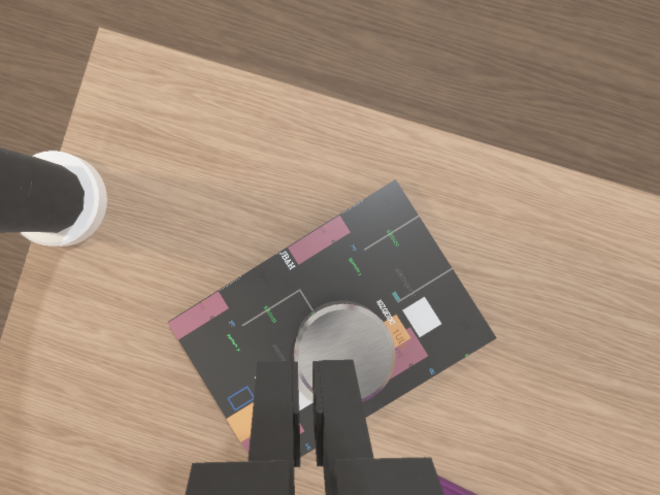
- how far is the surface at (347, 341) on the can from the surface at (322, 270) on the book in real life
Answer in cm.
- about 7 cm
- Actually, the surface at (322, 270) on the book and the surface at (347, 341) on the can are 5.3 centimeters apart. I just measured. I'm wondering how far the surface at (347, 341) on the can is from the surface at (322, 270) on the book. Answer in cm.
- 5.3 cm
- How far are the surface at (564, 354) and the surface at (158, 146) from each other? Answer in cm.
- about 32.6 cm
